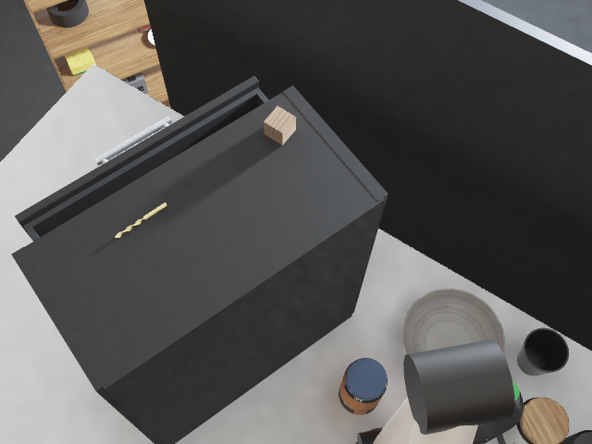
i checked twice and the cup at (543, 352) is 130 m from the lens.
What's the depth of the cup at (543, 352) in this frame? I think there's been a mix-up: it looks like 134.5 cm, not 130 m.
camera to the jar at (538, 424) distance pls About 115.2 cm
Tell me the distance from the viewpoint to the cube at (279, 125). About 93.7 cm
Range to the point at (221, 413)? About 129.6 cm
